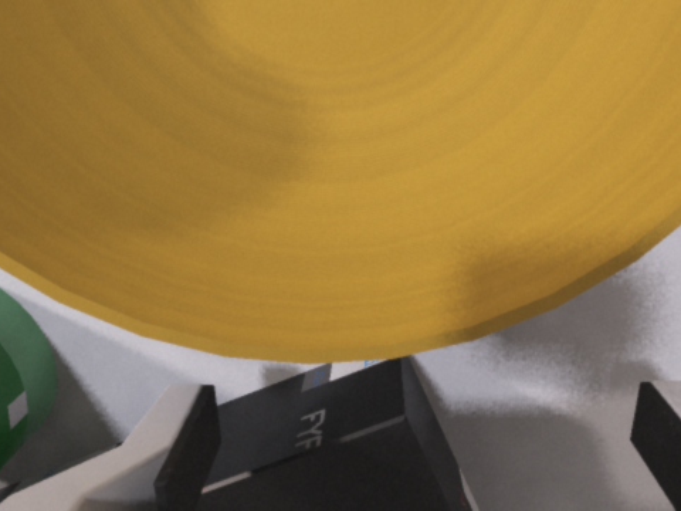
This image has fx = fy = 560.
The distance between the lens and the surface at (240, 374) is 167 millimeters.
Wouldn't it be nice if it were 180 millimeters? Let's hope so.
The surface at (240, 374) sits 167 millimeters from the camera.
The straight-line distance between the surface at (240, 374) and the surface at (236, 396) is 8 millimeters.
